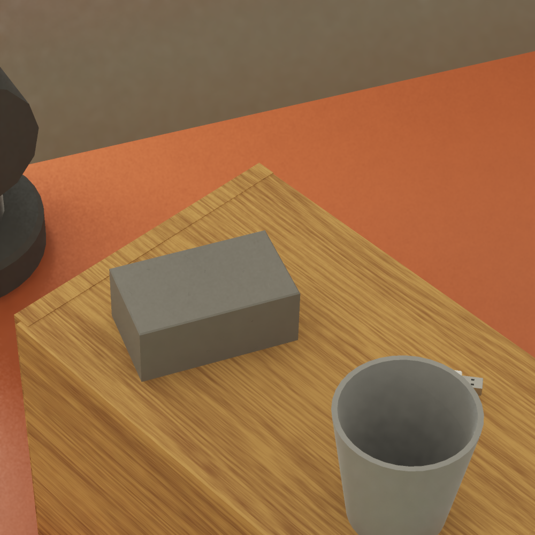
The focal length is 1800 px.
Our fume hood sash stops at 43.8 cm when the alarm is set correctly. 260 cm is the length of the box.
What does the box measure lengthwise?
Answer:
260 cm can't be right. It looks like about 10.4 cm.
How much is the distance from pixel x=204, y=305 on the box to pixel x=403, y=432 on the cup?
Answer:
Approximately 13.5 cm
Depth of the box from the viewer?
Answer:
Approximately 99.6 cm
